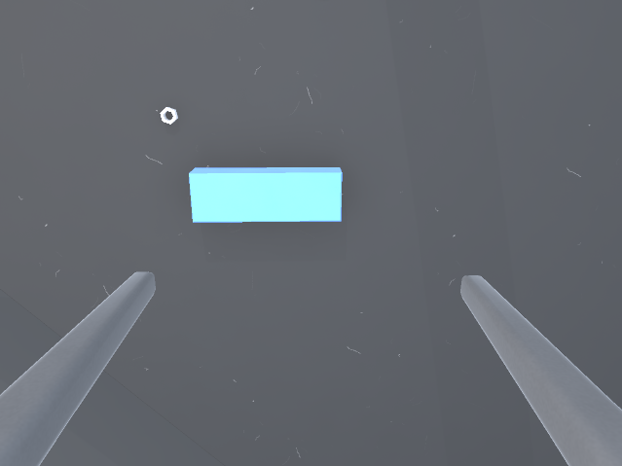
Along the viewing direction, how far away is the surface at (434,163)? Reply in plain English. The z-distance from the camera to the surface at (434,163) is 13.6 inches.
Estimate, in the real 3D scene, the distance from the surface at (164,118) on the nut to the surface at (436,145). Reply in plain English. The vector from the surface at (164,118) on the nut to the surface at (436,145) has a length of 7.4 inches.
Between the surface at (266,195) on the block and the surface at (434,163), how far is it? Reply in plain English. The direct distance between the surface at (266,195) on the block and the surface at (434,163) works out to 4.8 inches.
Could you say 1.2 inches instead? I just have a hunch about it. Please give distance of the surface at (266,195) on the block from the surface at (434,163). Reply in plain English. The surface at (266,195) on the block and the surface at (434,163) are 4.8 inches apart.
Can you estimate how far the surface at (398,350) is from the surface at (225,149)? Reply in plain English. A string stretched from the surface at (225,149) to the surface at (398,350) would measure 8.2 inches.
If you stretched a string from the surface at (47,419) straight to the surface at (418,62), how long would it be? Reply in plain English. A string stretched from the surface at (47,419) to the surface at (418,62) would measure 11.9 inches.
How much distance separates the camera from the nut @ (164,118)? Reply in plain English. The range from the camera to the nut @ (164,118) is 12.9 inches.
